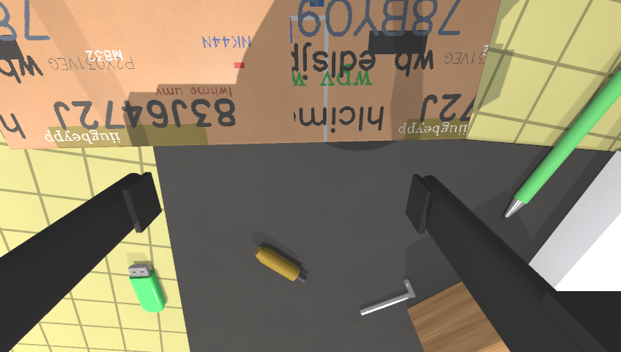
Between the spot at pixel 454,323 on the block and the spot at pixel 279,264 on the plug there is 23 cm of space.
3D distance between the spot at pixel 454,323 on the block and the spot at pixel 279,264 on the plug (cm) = 23
